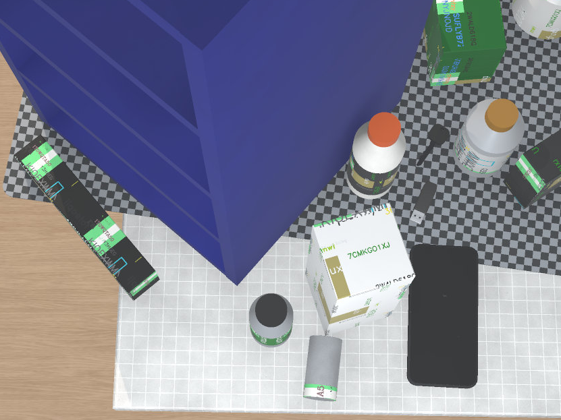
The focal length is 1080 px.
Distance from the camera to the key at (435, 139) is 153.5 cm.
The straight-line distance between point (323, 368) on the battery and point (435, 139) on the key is 36.9 cm.
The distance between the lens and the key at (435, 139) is 153.5 cm.
